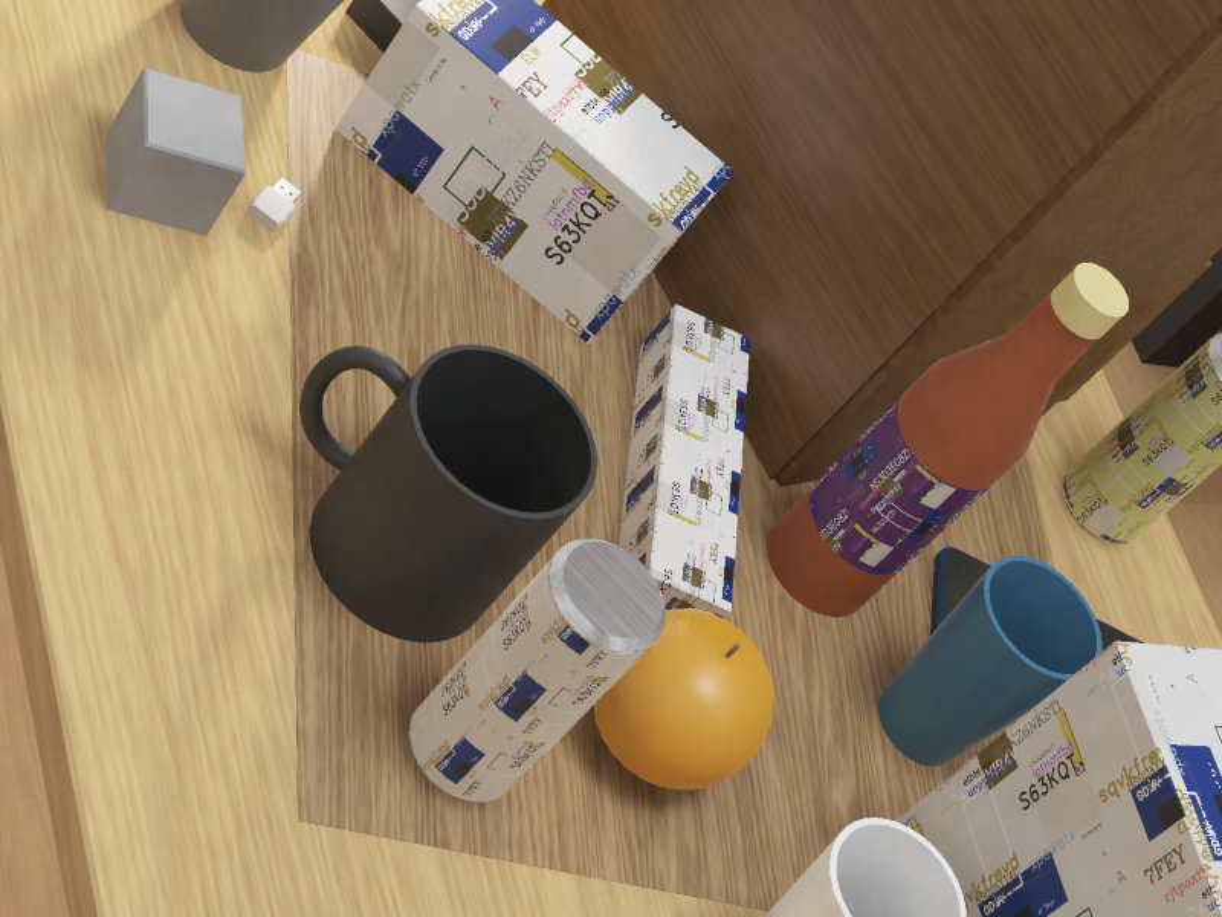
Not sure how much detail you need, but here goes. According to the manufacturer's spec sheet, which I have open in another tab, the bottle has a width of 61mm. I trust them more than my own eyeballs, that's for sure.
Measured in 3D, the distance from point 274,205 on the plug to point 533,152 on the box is 131mm.
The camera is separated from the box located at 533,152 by 1292mm.
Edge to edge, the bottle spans 61mm.
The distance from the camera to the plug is 1272mm.
